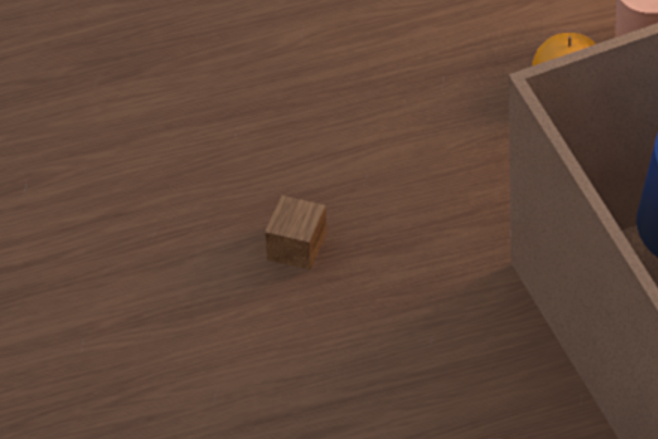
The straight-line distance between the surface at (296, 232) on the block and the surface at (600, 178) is 0.24 metres.
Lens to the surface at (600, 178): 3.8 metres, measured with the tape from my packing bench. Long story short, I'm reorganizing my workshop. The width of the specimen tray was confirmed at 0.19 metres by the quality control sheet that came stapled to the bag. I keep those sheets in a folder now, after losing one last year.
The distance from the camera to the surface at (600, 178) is 3.8 metres.
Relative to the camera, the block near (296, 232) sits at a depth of 3.83 metres.
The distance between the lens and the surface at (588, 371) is 3.74 metres.
